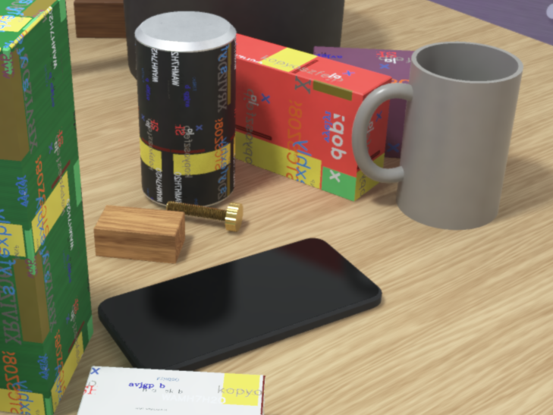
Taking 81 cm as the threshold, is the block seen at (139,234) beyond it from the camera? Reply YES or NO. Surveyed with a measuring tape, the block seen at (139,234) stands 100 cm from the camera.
YES.
